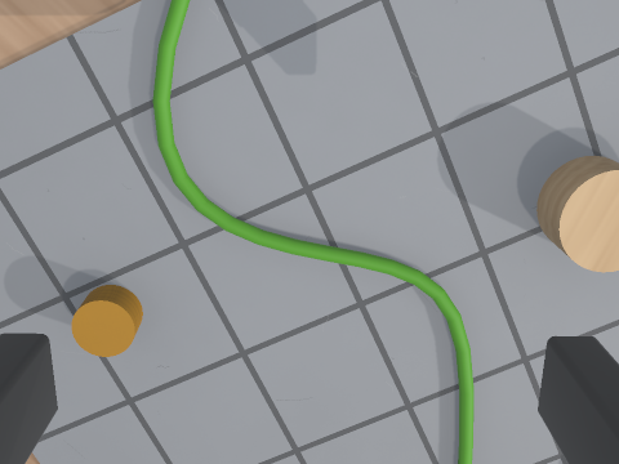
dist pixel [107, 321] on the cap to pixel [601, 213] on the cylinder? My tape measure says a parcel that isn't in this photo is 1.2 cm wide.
About 19.7 cm.
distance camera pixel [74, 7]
I'd estimate 25.1 cm.
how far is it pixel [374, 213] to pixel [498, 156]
5.5 cm
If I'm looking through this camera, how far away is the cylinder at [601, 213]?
25.5 cm from the camera.
